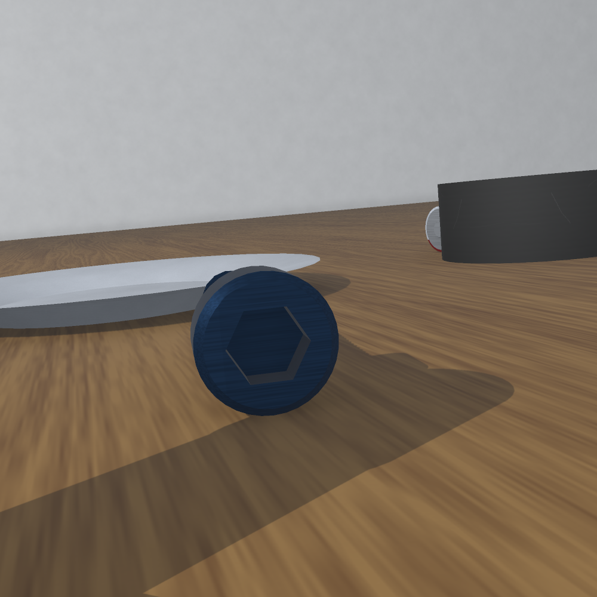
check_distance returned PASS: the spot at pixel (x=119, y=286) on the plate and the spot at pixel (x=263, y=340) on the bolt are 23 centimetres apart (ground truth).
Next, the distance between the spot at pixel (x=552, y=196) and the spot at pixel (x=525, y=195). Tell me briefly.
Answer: Straight line: 1.1 centimetres.
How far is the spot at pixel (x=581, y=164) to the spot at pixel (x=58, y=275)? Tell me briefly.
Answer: 238.1 centimetres
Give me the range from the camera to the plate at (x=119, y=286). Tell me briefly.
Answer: 34.3 centimetres.
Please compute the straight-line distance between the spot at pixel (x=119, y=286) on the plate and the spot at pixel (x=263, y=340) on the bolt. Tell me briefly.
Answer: Straight line: 23 centimetres.
